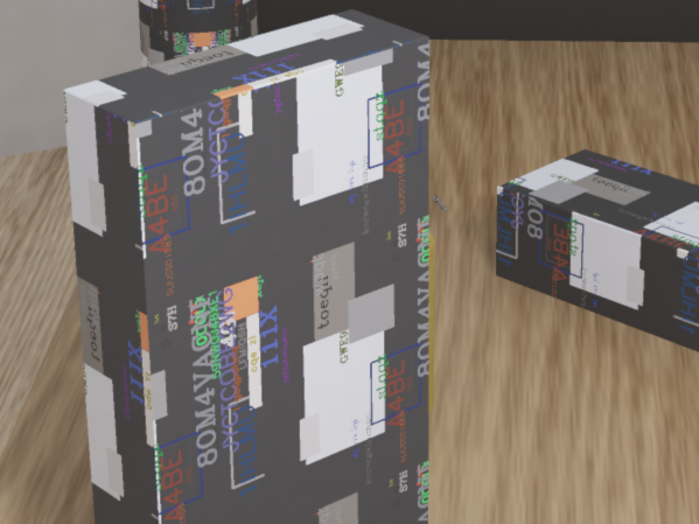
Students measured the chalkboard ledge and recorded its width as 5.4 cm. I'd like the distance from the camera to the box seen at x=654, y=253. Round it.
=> 140 cm
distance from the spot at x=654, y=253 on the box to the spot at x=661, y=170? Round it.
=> 28 cm
